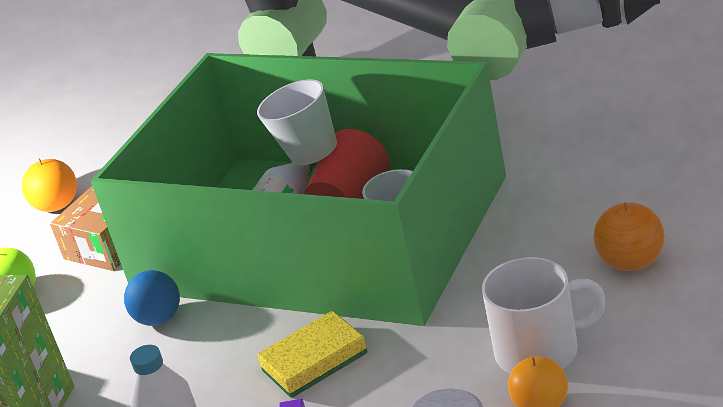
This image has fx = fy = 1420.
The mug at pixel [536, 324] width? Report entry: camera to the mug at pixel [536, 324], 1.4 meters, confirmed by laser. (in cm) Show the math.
Depth = 140.0 cm (your figure)
Endpoints: (487, 318), (604, 307)
Size in pixels = √((604 − 487)² + (318 − 307)²) = 118 px
True size = depth × size in pixels ÷ focal length = 140.0 × 118 ÷ 1420 = 11.6 cm
